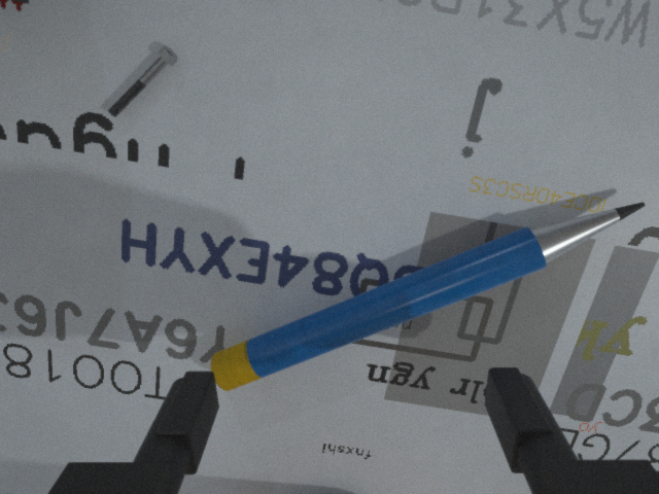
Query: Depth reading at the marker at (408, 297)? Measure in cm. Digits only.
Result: 15.2
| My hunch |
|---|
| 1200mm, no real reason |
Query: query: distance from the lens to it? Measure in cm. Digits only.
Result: 15.2
